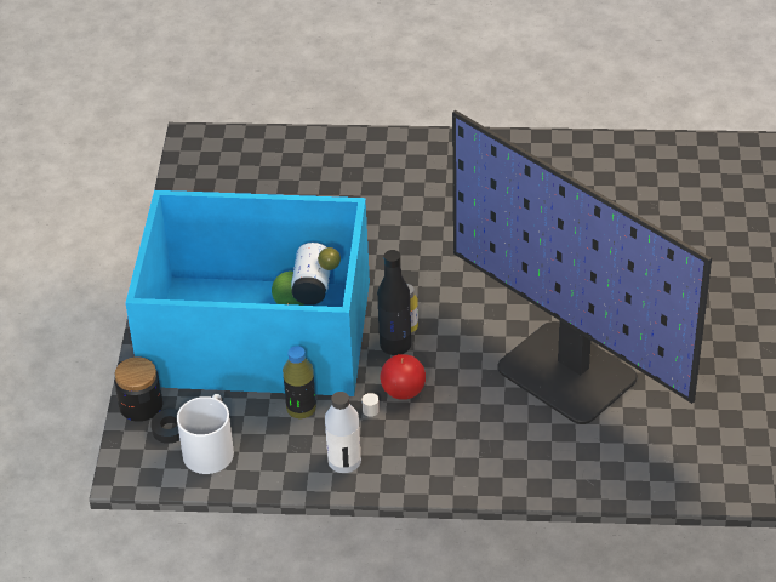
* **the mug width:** 0.09 meters
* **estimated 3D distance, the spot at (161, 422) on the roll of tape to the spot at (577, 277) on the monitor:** 0.8 meters
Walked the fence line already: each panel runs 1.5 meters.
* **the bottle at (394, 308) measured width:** 0.06 meters
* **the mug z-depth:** 3.45 meters
